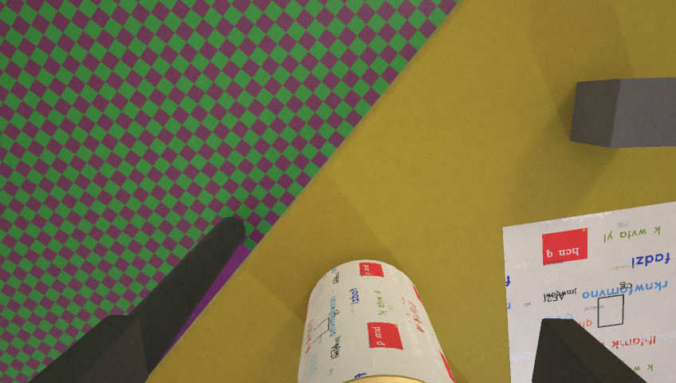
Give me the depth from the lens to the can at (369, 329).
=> Close to 0.161m.
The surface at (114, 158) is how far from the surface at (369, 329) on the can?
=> Roughly 1.148m in a straight line.
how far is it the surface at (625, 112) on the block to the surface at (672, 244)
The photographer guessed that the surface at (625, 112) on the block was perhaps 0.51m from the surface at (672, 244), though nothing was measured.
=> ~0.114m
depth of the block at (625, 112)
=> 0.182m or so.
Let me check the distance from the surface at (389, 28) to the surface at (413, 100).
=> I get 0.88m.
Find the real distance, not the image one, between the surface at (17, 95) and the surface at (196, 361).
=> Roughly 1.187m in a straight line.
